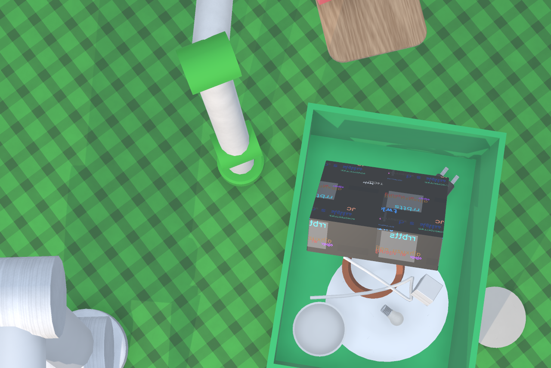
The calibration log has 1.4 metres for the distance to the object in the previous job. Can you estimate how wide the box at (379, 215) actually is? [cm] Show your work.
Distance from the camera ≈ 166.9 cm
Opposite edges: (313, 204), (444, 224)
Apparent span = √((444 − 313)² + (224 − 204)²) = 133 px
Focal length ≈ 1140 px
True span = distance from the camera × apparent span ÷ focal length = 166.9 × 133 ÷ 1140 = 19.5 cm
